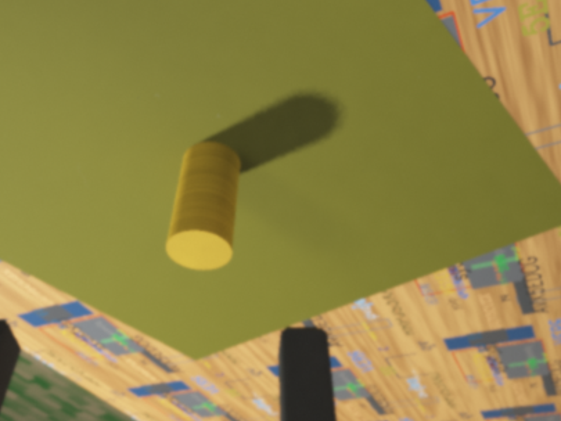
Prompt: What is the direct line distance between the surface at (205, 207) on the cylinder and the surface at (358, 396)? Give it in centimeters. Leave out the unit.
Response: 34.9

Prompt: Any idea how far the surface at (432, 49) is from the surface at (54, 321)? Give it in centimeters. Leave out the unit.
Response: 36.5

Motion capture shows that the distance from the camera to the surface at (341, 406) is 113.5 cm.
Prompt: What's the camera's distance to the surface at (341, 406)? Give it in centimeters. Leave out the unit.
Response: 113.5

